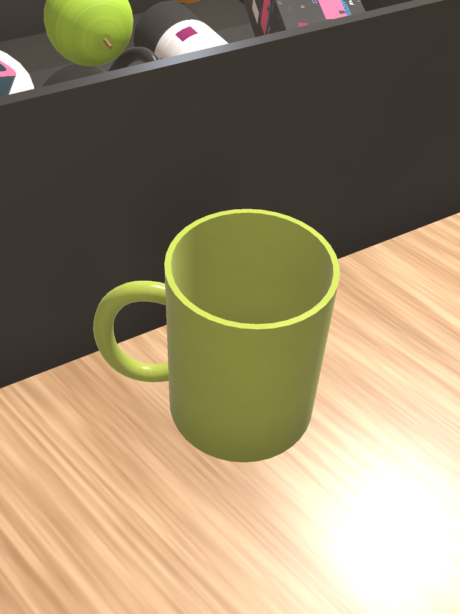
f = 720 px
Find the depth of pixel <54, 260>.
approximately 0.367m

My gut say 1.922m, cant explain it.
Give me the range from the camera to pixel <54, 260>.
approximately 0.367m

